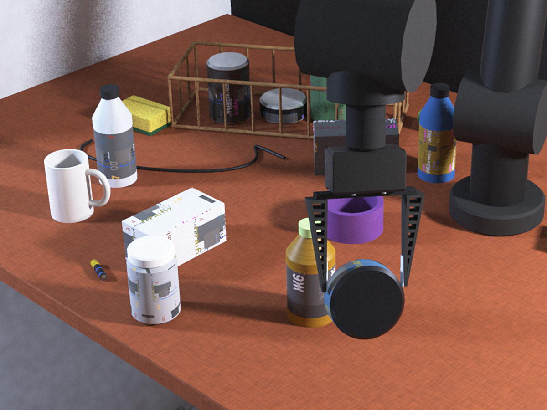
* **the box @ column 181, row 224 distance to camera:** 176 centimeters
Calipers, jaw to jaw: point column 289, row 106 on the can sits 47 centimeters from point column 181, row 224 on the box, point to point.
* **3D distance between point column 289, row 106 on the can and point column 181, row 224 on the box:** 47 centimeters
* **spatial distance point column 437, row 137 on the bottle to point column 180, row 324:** 53 centimeters
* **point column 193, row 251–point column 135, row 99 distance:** 49 centimeters
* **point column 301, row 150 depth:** 206 centimeters
